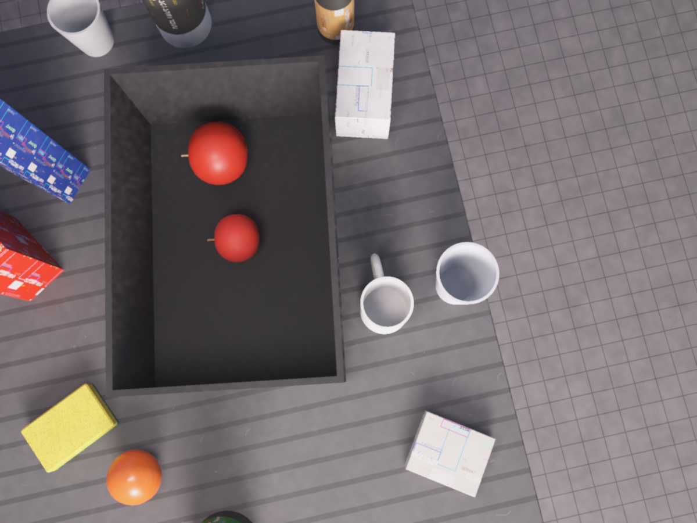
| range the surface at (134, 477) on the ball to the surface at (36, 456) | 16cm |
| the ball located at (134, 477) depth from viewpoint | 86cm |
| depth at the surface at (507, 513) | 91cm |
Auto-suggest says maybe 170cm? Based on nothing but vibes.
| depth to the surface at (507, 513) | 91cm |
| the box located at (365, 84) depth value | 93cm |
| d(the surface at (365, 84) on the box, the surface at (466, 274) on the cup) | 29cm |
